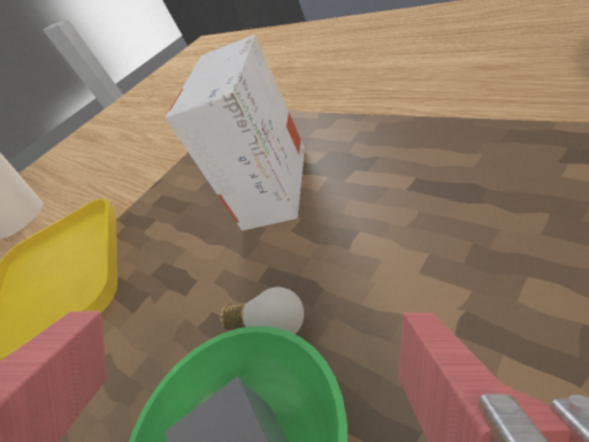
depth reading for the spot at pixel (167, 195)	35.6 centimeters
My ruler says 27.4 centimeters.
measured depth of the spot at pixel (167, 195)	27.4 centimeters
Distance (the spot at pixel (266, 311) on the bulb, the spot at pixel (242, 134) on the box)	7.7 centimeters
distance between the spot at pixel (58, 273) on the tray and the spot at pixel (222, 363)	16.6 centimeters
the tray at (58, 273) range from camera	25.2 centimeters
